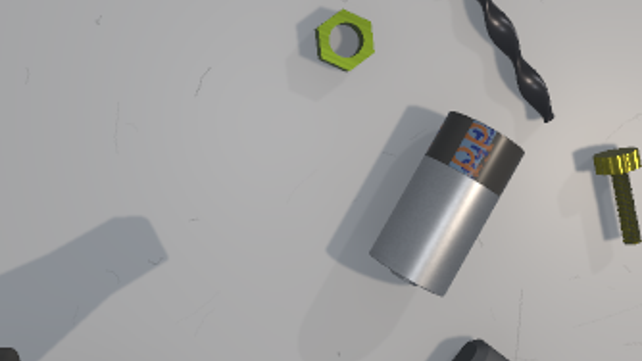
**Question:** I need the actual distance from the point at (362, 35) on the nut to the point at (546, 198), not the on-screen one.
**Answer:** 8.2 cm

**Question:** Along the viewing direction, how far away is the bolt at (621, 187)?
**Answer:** 25.6 cm

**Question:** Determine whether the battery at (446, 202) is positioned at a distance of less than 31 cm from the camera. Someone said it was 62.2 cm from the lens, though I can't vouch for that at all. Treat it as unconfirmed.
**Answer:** yes

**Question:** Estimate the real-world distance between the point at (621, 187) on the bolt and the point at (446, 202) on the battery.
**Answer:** 6.5 cm

